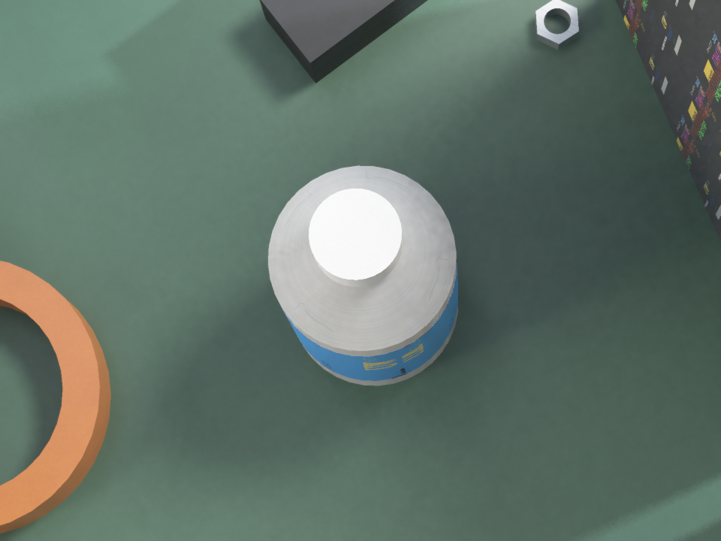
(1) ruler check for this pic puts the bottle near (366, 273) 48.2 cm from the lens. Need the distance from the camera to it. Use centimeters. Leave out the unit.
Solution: 48.2
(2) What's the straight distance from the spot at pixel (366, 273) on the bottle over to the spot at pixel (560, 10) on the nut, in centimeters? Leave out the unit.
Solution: 13.9
